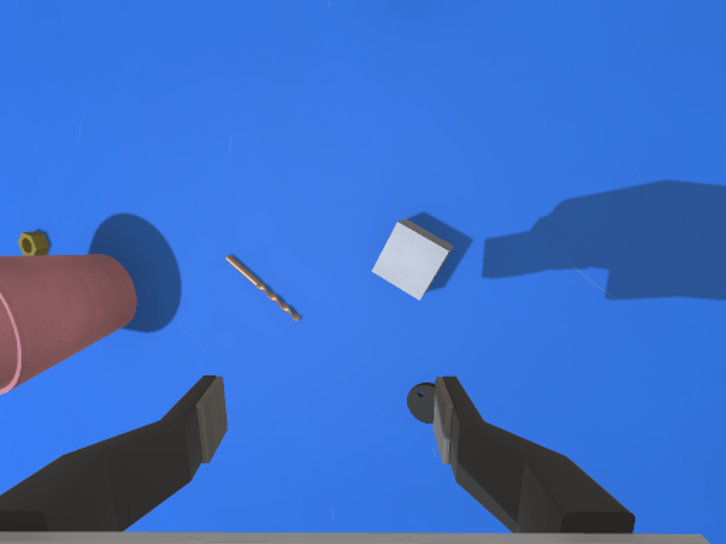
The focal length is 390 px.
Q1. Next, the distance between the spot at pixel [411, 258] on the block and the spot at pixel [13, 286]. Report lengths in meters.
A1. 0.22

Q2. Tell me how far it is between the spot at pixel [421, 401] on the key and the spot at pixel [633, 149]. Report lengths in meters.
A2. 0.16

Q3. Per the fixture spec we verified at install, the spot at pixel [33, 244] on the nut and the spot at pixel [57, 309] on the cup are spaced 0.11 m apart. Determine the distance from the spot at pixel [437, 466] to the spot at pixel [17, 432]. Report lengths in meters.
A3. 0.41

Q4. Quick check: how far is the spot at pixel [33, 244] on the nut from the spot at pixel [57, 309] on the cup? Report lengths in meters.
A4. 0.11

